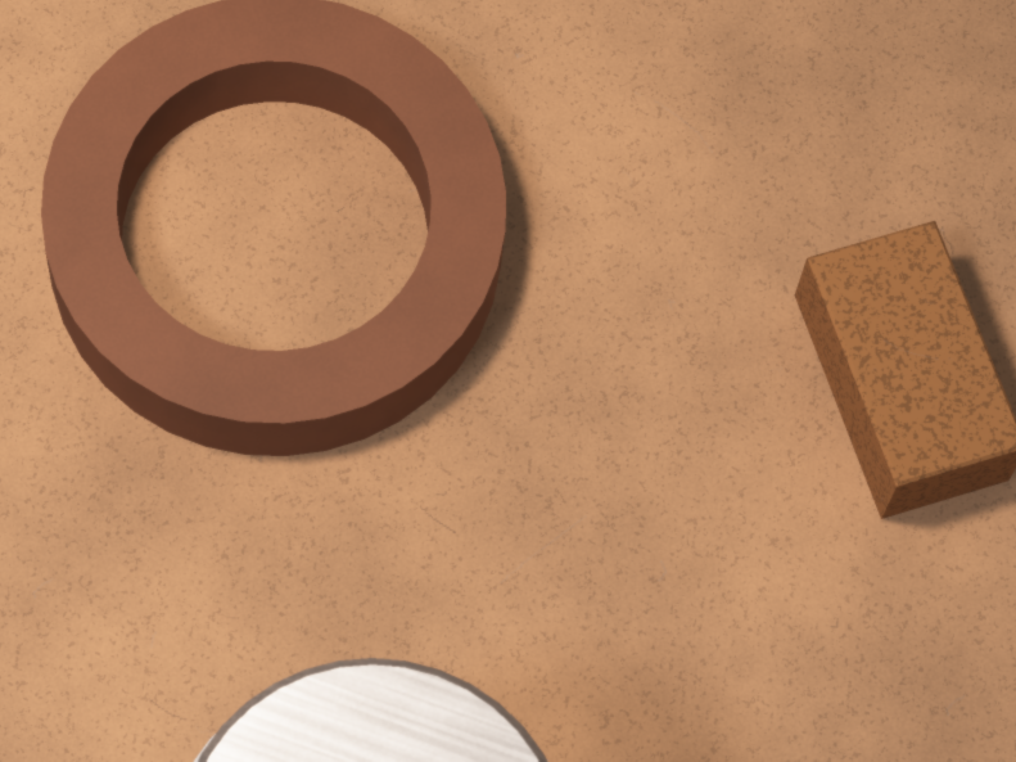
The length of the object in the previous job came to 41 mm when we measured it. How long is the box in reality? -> ~64 mm
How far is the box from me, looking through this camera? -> ~844 mm
